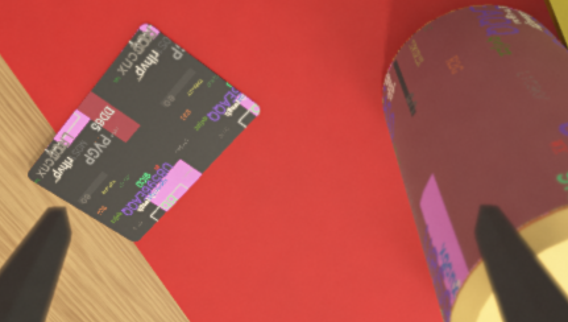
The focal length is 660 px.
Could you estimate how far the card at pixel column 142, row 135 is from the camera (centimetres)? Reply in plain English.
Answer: Its depth is about 25.7 centimeters.
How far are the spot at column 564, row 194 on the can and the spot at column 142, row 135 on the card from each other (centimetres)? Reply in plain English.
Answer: Straight line: 16.6 centimeters.
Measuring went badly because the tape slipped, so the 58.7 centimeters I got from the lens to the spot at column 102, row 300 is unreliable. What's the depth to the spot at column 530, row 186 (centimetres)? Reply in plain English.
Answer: Estimated at 14.2 centimeters.
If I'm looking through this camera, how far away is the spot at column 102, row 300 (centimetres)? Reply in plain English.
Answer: Depth: 30.7 centimeters.
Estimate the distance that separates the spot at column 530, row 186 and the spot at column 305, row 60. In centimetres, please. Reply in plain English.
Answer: About 11.7 centimeters.
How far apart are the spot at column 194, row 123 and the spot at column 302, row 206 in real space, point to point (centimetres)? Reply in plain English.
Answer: Around 5.8 centimeters.
